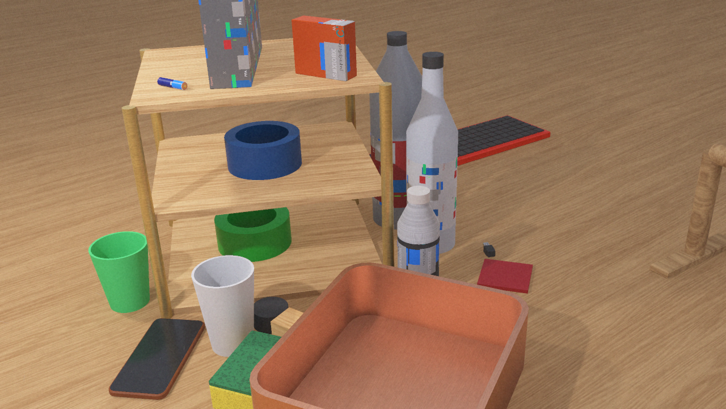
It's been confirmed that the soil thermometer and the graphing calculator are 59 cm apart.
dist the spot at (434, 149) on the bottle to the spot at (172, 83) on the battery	37 cm.
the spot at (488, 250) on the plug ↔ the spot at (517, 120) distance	56 cm.
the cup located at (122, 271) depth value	97 cm.
